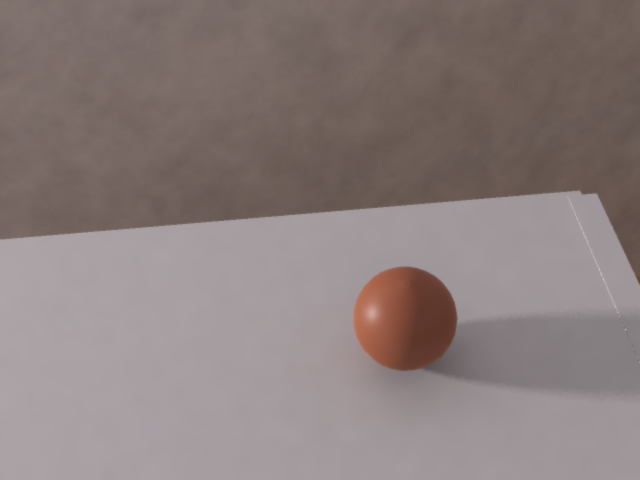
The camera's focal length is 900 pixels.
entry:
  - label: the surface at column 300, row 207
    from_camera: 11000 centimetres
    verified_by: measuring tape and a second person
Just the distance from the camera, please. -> 11000 centimetres can't be right. It looks like about 101.1 centimetres.
